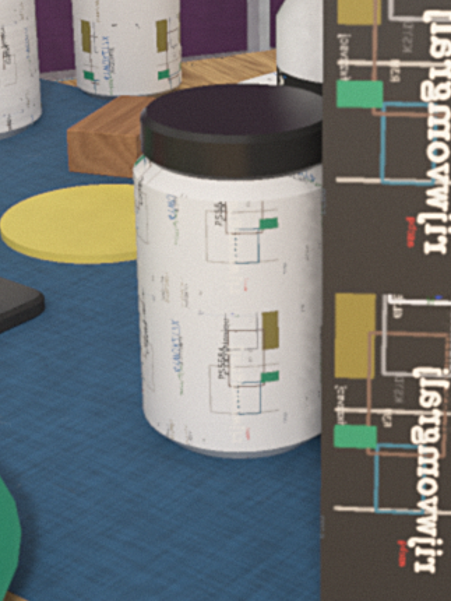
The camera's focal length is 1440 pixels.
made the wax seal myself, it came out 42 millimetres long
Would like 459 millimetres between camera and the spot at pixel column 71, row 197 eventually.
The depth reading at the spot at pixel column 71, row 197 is 721 millimetres.
